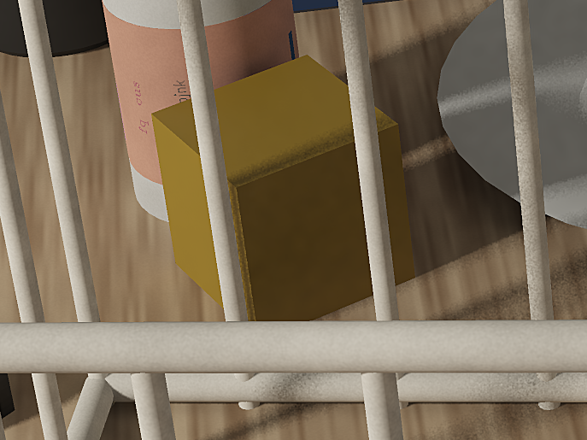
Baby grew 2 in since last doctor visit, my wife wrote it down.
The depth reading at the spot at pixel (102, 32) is 43 in.
